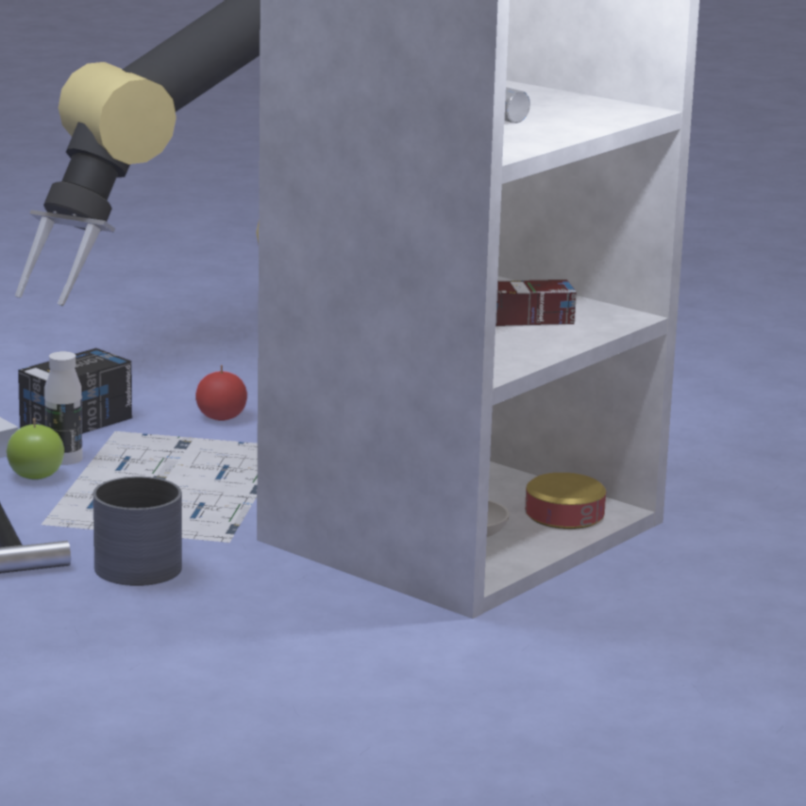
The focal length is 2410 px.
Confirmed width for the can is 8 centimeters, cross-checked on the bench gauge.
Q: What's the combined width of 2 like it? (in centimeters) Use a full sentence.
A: That comes to 16 centimeters.
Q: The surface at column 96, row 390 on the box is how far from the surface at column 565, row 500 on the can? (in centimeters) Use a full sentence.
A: The Euclidean distance from the surface at column 565, row 500 on the can to the surface at column 96, row 390 on the box measures 59 centimeters.
